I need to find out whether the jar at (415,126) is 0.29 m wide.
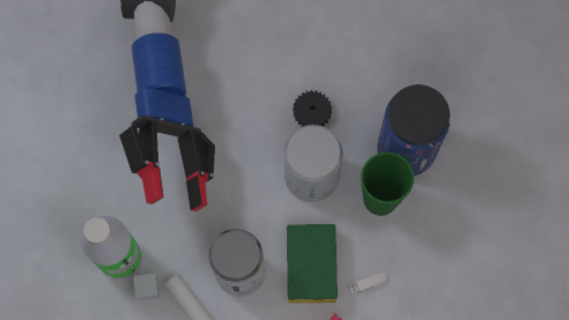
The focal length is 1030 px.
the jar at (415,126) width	0.08 m
